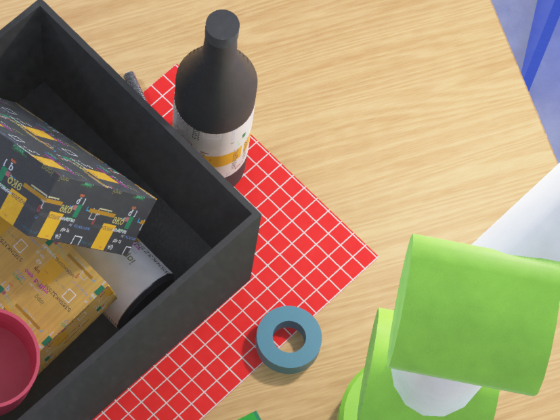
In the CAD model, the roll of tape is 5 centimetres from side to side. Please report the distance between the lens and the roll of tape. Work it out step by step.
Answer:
Real span ≈ 5.0 cm (from the question)
Edge pixels: (256, 331), (319, 347)
Apparent span = √((319 - 256)² + (347 - 331)²) = 65 px
Focal length ≈ 2250 px
Depth = focal length × real span / apparent span = 2250 × 5.0 / 65 = 173.1 cm
